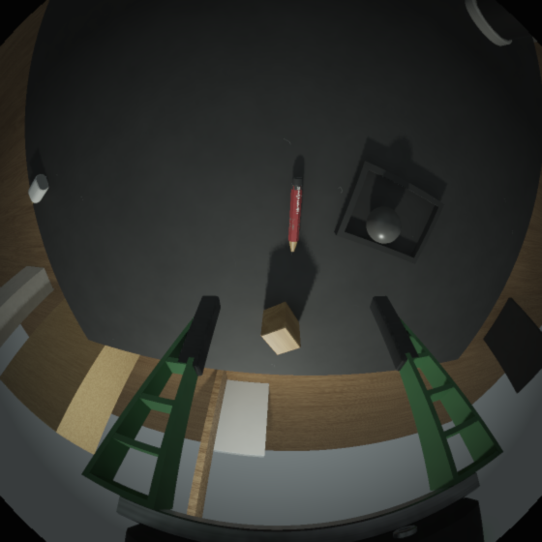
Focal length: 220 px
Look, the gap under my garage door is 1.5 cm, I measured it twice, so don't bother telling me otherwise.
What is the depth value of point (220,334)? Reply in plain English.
Roughly 32.4 cm.

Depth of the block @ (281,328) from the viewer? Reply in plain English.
Looks like 24.5 cm.

